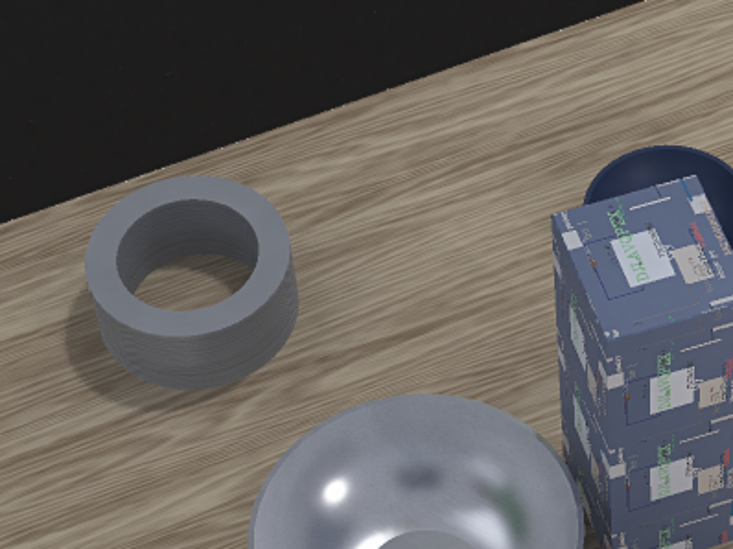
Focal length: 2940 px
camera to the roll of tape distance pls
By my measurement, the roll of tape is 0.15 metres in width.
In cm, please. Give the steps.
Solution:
True span = 15.0 cm, as given
Edge pixels: (94, 307), (292, 257)
Span in the image = √((292 - 94)² + (307 - 257)²) = 204 px
Distance = focal length × true span / span in the image = 2940 × 15.0 / 204 = 216.2 cm
